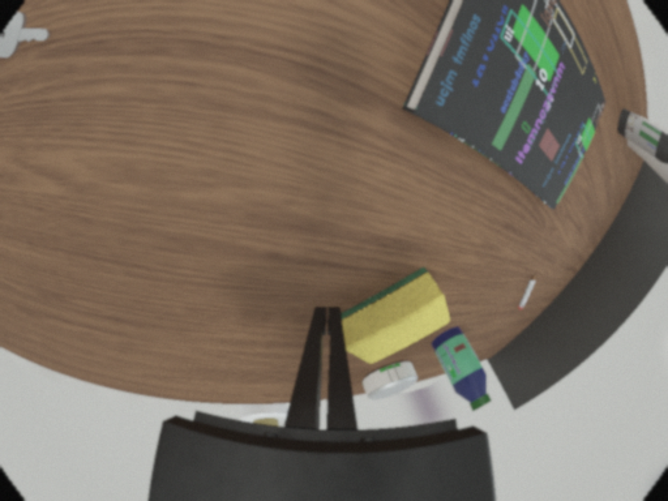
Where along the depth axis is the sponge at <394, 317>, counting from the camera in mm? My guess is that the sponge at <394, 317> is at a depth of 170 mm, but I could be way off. 182
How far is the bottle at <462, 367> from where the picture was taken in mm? 271
